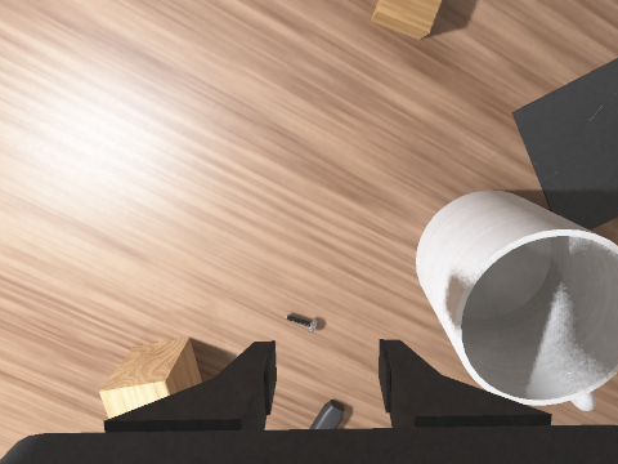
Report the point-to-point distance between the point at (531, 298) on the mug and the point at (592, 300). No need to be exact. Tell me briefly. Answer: Approximately 2 inches.
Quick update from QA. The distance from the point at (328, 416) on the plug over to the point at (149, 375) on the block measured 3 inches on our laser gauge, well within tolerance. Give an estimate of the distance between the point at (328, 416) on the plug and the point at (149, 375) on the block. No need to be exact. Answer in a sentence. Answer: I'll go with the given 3 inches.
